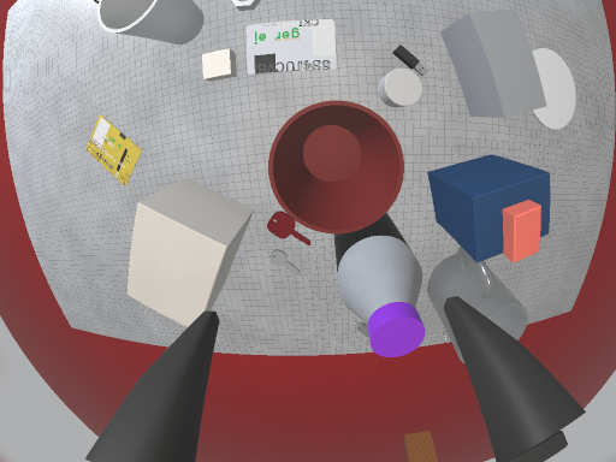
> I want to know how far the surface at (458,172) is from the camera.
Relative to the camera, the surface at (458,172) sits at a depth of 0.23 m.
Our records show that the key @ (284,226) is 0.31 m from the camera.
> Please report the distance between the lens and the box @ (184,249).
The distance from the camera to the box @ (184,249) is 0.22 m.
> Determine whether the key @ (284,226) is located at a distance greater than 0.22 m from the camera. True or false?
true
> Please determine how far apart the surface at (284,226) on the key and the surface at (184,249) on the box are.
As the crow flies, the surface at (284,226) on the key to the surface at (184,249) on the box is 0.12 m.
